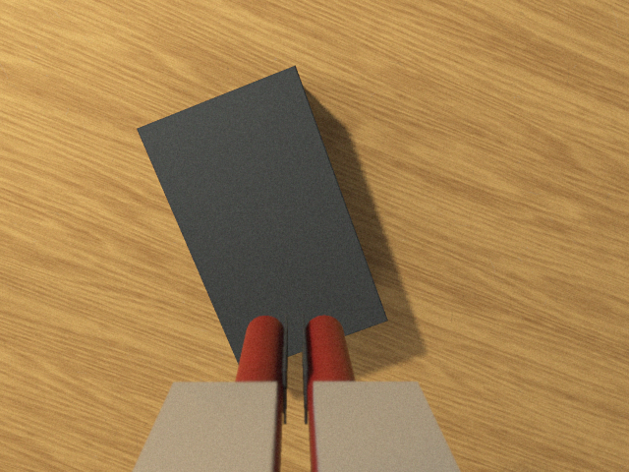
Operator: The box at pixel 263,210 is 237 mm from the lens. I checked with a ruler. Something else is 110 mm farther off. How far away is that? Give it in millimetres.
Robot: 347
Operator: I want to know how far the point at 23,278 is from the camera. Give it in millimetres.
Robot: 281
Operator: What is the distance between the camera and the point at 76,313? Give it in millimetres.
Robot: 287
